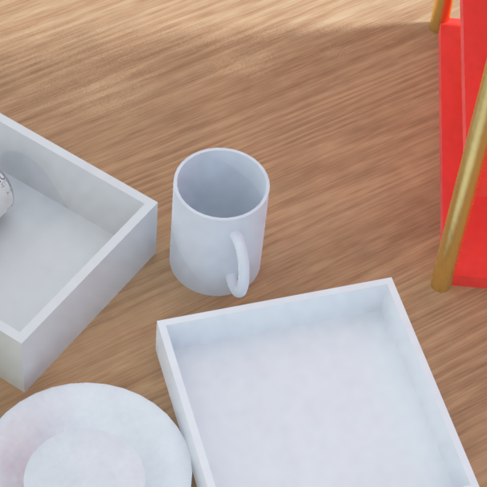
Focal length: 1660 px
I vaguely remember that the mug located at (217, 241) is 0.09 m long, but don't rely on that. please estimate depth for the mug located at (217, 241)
1.51 m
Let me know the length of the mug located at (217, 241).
0.14 m
